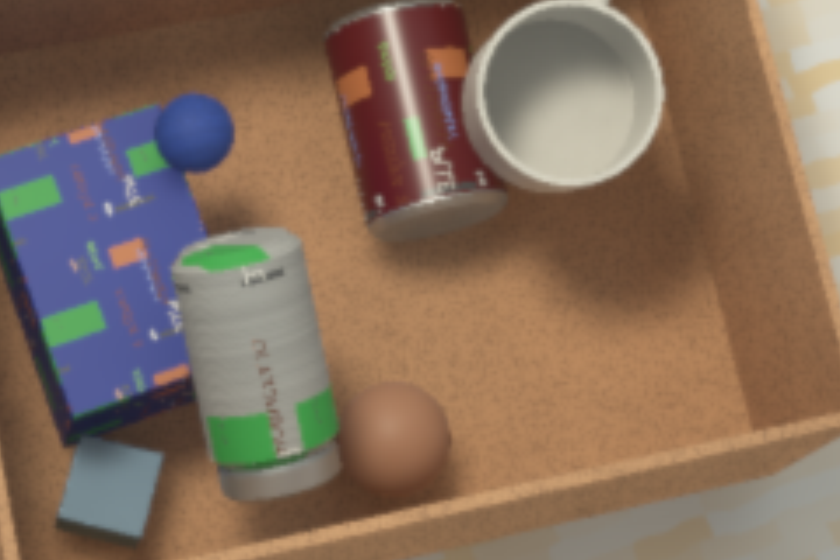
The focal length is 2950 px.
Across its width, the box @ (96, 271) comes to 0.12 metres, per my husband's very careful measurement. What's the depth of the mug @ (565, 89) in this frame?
2.03 metres
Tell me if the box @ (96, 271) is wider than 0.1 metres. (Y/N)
Y
